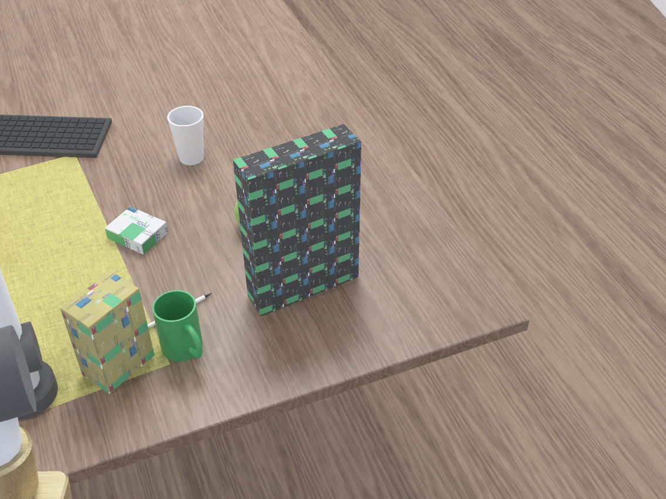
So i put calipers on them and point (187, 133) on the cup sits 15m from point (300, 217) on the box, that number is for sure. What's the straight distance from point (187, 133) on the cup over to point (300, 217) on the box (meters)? It looks closer to 0.46m, so I'd double-check that 15m.
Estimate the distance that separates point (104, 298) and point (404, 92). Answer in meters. I'd say 2.26m.
